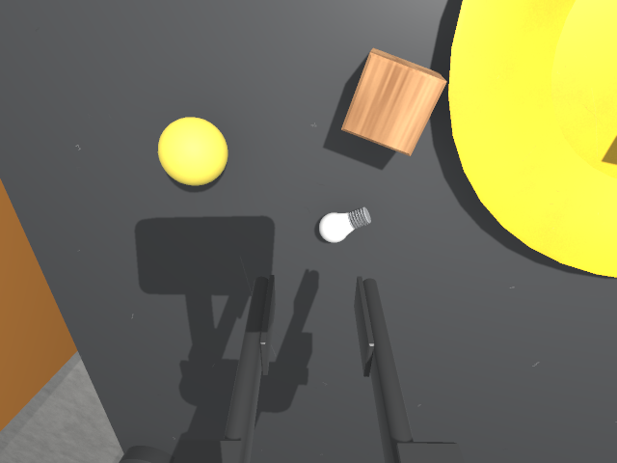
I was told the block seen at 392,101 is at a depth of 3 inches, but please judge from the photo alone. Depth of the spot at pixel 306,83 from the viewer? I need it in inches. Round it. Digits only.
9
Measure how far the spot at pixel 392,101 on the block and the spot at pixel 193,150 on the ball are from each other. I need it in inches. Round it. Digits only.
5
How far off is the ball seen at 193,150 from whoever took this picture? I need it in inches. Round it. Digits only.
9
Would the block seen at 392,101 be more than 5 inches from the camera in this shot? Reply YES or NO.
YES
